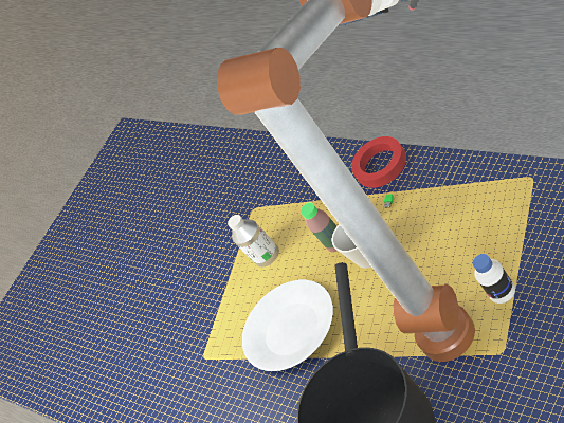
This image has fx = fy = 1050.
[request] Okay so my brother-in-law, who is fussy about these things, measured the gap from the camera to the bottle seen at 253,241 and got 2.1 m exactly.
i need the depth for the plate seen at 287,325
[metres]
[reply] 2.02
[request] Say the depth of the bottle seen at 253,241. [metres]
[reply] 2.1
